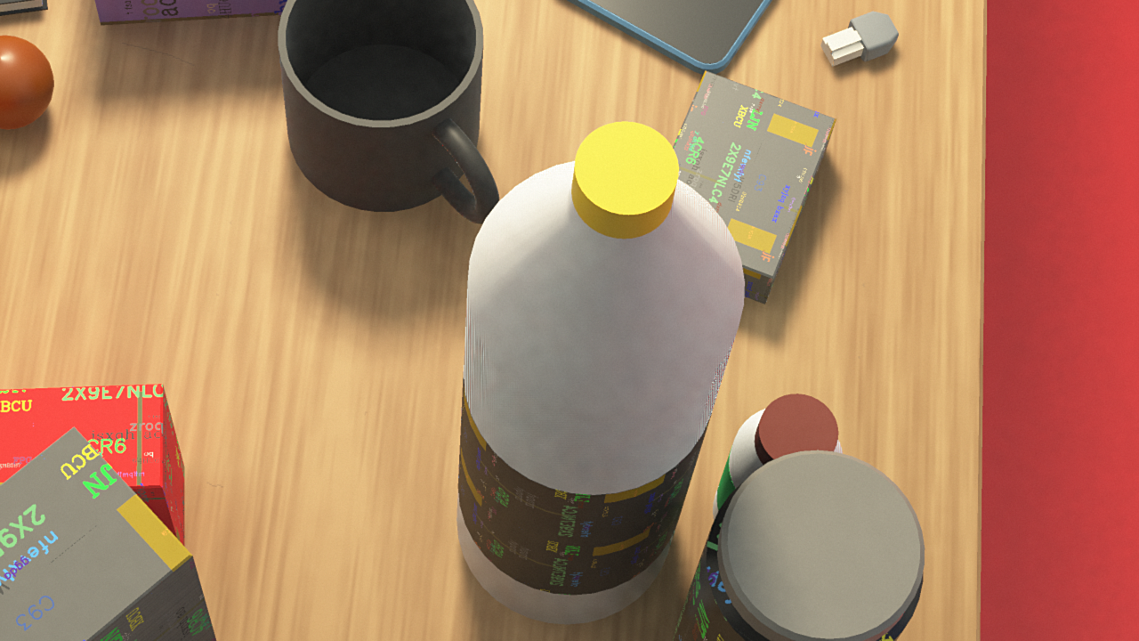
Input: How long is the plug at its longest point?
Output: 3.4cm
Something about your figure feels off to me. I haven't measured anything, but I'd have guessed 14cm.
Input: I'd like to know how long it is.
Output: 3.4cm
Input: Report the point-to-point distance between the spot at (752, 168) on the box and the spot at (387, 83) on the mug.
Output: 16.5cm
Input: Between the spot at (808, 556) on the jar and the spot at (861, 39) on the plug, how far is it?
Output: 32.2cm
